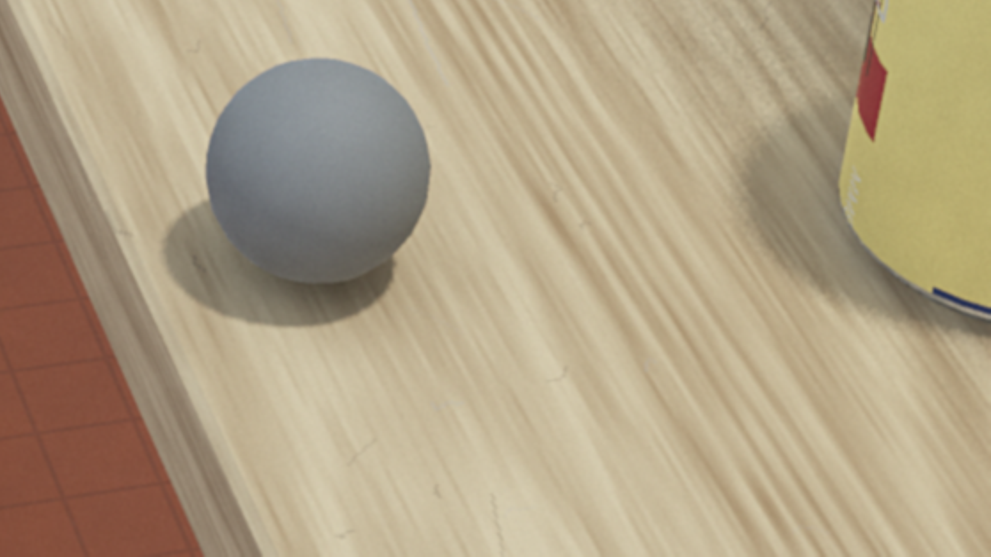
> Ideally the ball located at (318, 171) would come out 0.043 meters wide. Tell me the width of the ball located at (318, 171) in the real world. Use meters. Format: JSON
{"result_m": 0.042}
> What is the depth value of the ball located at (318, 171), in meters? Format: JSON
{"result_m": 0.722}
